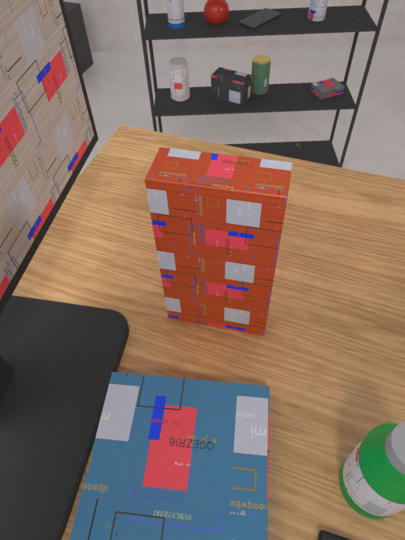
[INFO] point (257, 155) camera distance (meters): 0.602
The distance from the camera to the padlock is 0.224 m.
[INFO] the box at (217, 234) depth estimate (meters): 0.324
